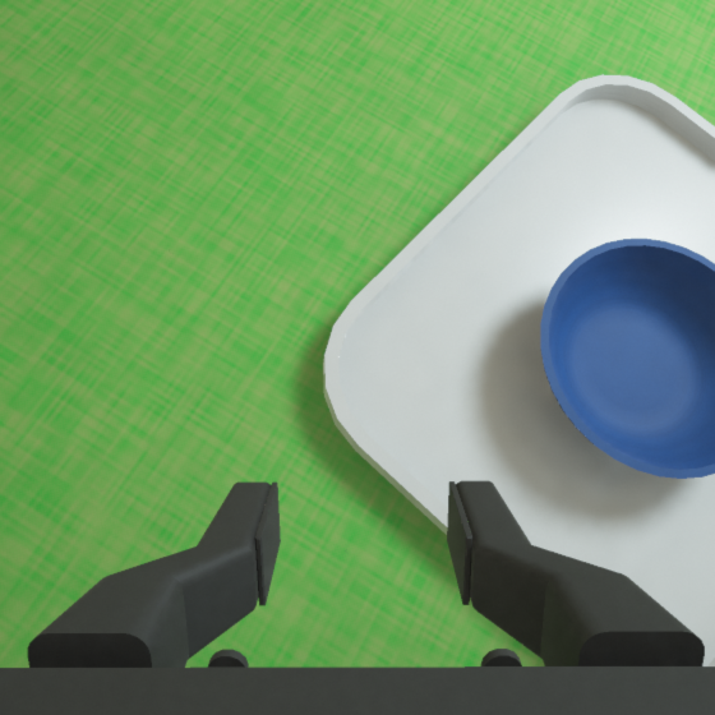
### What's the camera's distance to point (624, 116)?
Somewhere near 10.3 inches.

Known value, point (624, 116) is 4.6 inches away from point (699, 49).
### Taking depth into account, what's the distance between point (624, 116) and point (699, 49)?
It comes to 4.6 inches.

